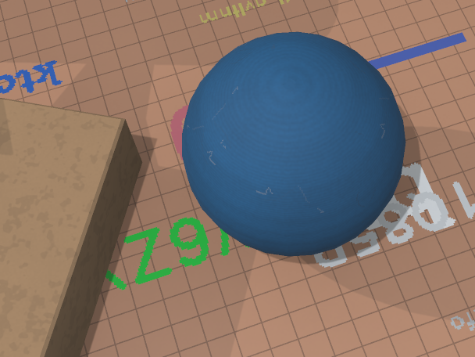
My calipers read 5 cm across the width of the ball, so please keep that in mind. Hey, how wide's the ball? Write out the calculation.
Actual size = 5.0 cm (from the question)
Answer: 5.0 cm
